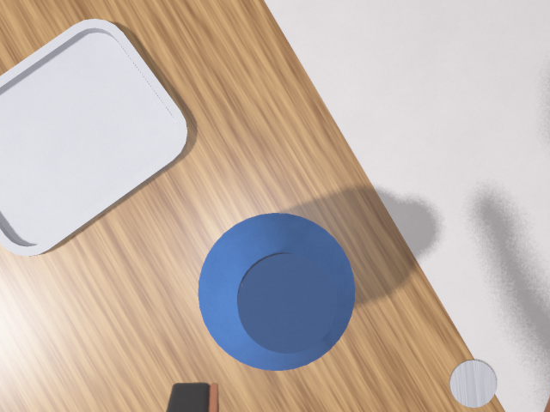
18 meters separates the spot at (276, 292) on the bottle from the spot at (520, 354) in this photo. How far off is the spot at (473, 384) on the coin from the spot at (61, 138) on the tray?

0.252 meters.

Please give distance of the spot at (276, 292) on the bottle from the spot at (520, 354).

It looks closer to 0.214 meters, so I'd double-check that 18 meters.

